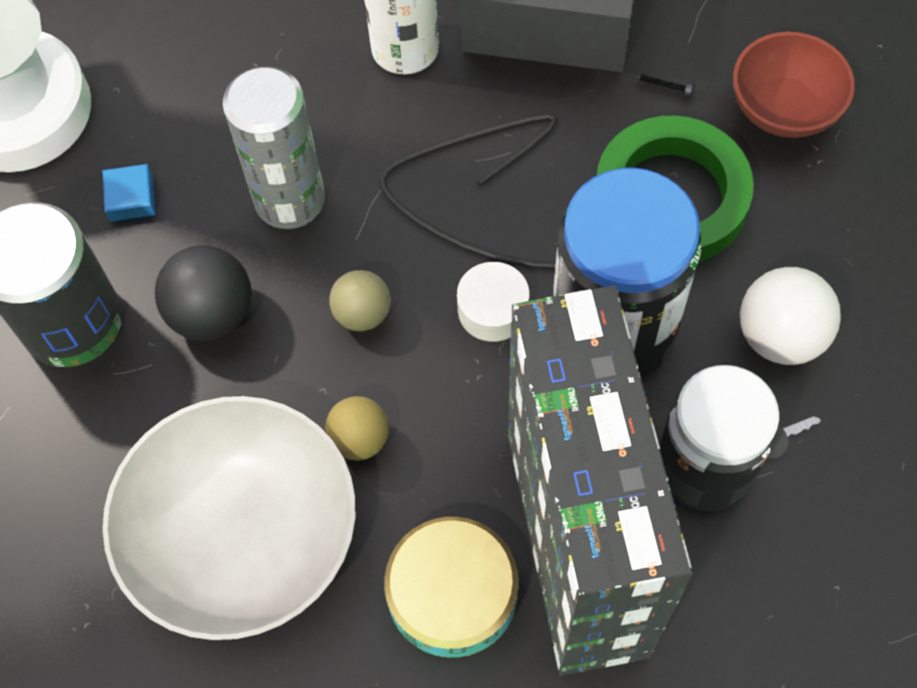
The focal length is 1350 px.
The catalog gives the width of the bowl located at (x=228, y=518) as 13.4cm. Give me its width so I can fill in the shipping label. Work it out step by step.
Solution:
Physical span ≈ 13.4 cm (given)
No estimate is needed, so the answer is 13.4 cm.
